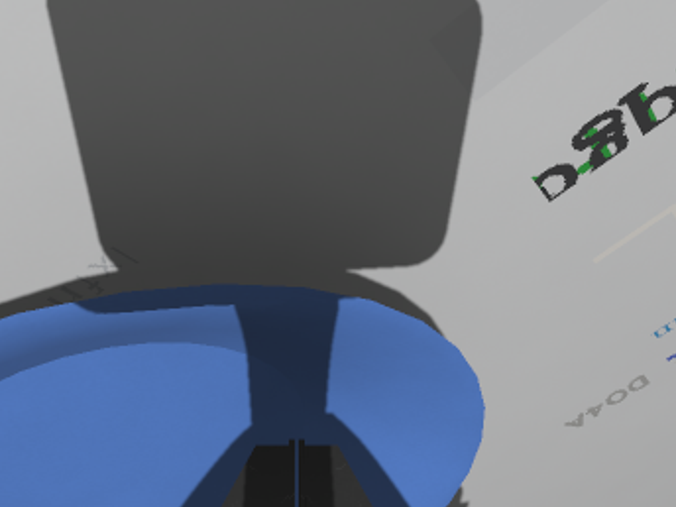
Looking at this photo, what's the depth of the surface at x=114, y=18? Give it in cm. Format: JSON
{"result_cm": 9.5}

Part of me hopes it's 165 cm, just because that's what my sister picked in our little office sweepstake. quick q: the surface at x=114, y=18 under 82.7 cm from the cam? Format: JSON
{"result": true}

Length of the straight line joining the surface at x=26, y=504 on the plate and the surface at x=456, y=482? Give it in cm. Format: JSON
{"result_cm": 8.6}

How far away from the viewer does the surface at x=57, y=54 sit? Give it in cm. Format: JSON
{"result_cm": 9.6}

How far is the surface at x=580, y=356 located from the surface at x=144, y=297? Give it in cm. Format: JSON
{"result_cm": 13}

